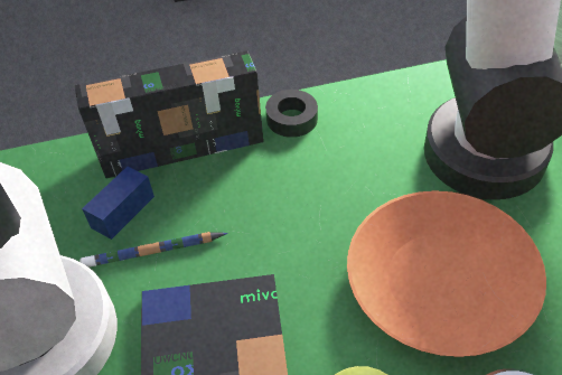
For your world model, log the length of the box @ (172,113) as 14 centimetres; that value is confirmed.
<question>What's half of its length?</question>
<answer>7 centimetres.</answer>
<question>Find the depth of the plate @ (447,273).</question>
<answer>50.2 centimetres.</answer>
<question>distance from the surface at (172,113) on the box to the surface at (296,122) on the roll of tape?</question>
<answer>11.1 centimetres.</answer>
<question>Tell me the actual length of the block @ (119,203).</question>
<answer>5.9 centimetres.</answer>
